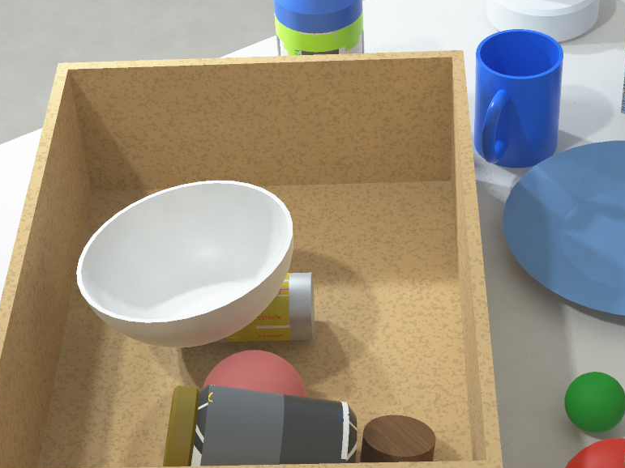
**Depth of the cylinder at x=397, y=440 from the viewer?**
958 millimetres

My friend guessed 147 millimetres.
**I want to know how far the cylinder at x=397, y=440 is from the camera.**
958 millimetres

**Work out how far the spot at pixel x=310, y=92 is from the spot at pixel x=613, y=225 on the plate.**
248 millimetres

